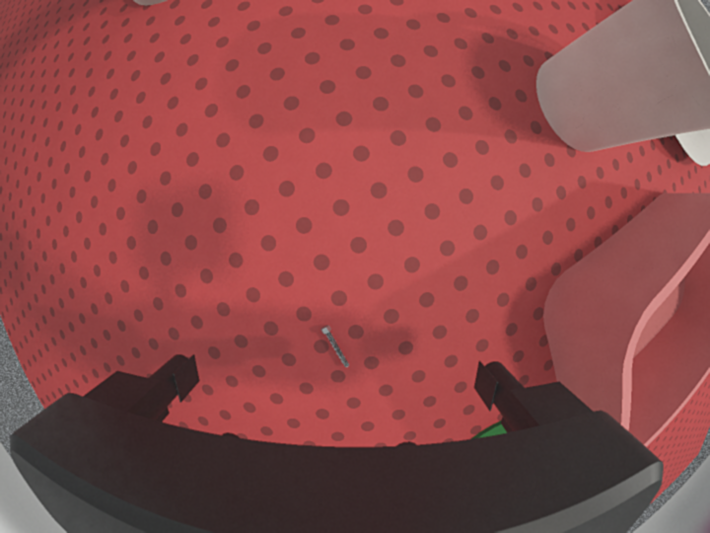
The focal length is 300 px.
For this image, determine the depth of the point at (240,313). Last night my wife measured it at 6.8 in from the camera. The depth is 6.8 in.
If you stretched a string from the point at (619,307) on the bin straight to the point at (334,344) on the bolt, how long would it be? Straight line: 6.4 in.
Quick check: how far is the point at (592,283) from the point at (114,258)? I get 12.4 in.
